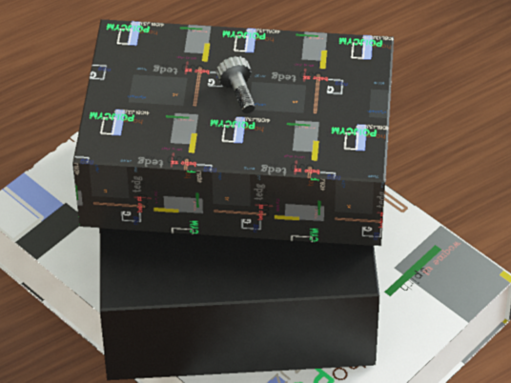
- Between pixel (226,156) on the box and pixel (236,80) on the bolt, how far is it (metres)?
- 0.035 meters.
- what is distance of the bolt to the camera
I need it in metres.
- 0.883 meters.
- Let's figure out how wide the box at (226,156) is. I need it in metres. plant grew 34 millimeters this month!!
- 0.092 meters.
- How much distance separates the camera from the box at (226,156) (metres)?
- 0.867 meters.
